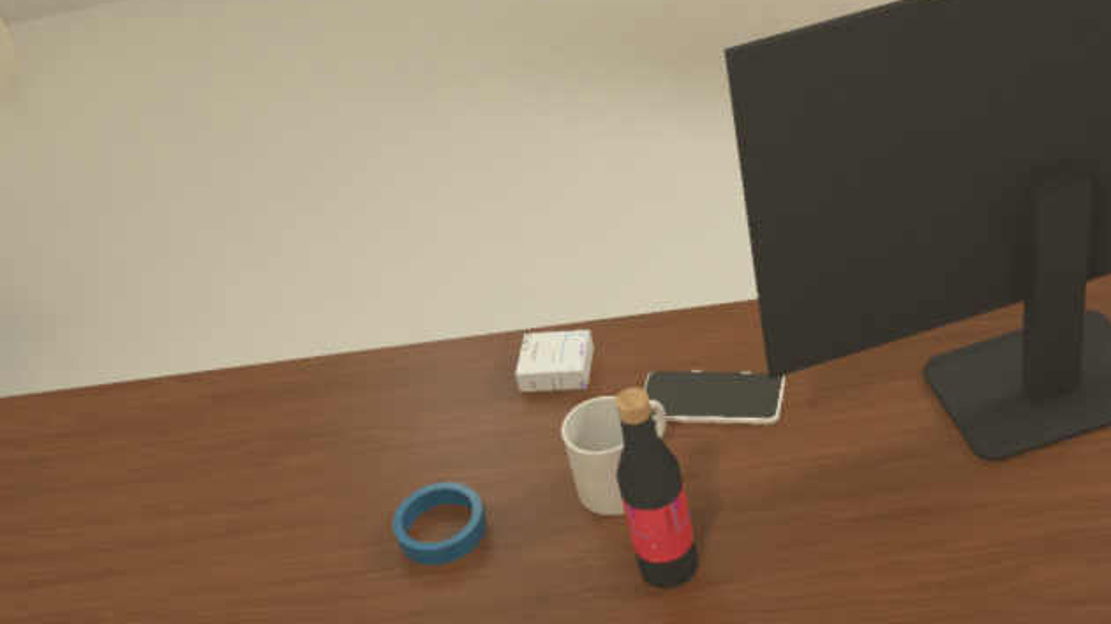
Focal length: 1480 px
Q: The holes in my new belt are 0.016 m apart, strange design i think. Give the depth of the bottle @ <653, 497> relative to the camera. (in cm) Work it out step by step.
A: Actual size ≈ 5.6 cm
Edges: (622, 493), (681, 482)
Apparent size = sqrt((681 - 622)^2 + (493 - 482)^2) = 60 px
Distance = focal length * actual size / apparent size = 1480 * 5.6 / 60 = 138.1 cm
